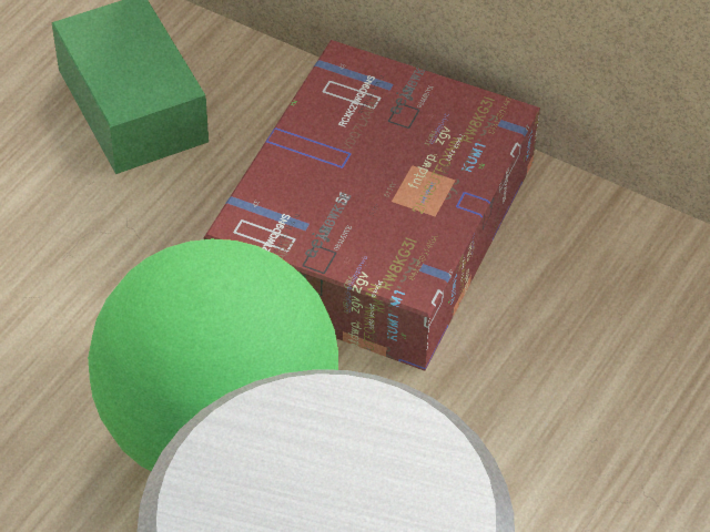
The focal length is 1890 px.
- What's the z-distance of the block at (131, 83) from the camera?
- I'd say 561 millimeters.
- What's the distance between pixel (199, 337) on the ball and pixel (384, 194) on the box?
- 96 millimeters
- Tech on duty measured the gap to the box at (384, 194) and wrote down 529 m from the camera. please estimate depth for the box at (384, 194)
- That 529 m doesn't fit this picture. I'd estimate 529 millimeters.
